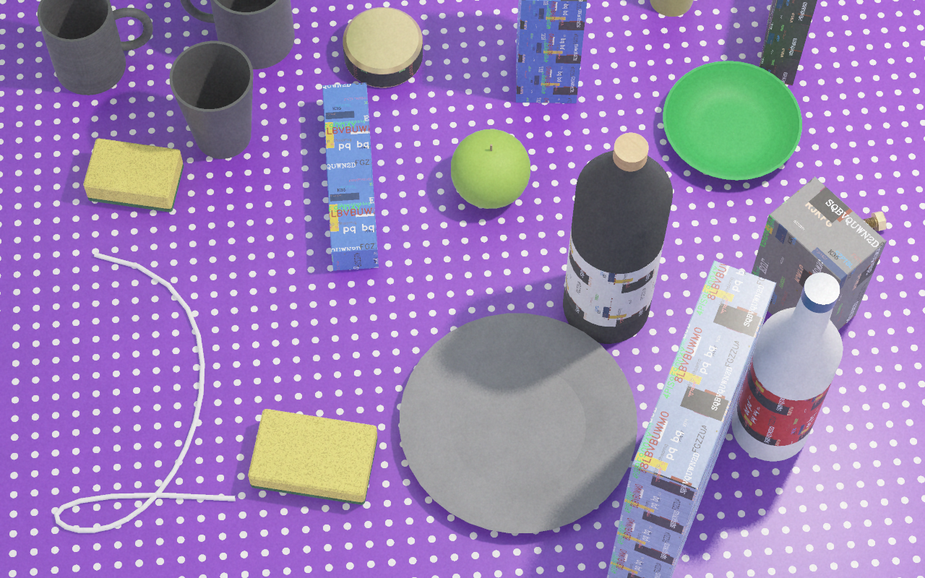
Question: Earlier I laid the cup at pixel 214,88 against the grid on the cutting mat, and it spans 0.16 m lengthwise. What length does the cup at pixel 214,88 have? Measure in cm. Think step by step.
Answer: True span = 16.0 cm (as stated)
There's nothing to calculate: the length is 16.0 cm.
